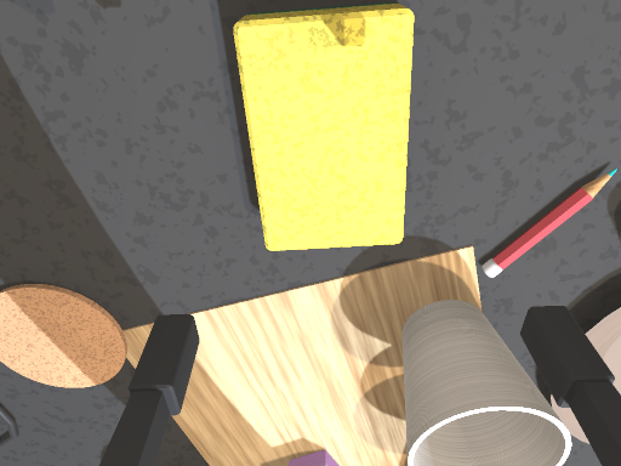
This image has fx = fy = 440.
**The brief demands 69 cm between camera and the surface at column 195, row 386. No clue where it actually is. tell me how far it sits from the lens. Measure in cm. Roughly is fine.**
roughly 33 cm

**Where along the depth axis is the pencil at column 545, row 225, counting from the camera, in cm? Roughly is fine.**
roughly 25 cm

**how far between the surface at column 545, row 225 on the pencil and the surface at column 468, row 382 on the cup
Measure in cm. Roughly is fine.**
roughly 10 cm

